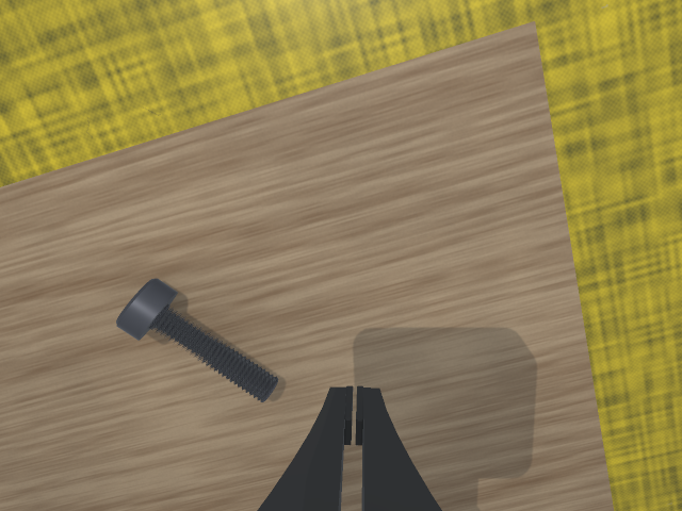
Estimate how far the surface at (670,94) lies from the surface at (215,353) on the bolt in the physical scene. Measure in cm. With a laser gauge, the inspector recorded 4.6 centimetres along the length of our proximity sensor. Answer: 16.3 centimetres
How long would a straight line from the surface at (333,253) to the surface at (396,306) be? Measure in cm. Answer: 2.9 centimetres
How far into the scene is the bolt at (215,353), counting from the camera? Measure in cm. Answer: 15.6 centimetres
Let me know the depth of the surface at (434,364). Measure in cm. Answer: 16.7 centimetres
